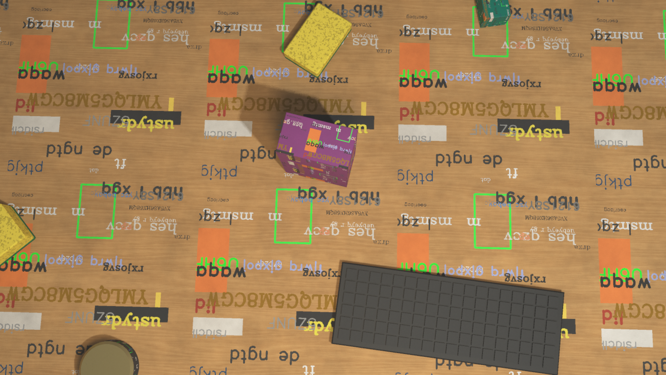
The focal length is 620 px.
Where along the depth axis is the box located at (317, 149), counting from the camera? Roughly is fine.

0.87 meters

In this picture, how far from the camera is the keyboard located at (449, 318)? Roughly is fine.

0.98 meters

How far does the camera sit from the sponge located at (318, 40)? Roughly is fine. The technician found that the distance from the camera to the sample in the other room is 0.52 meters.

1.04 meters

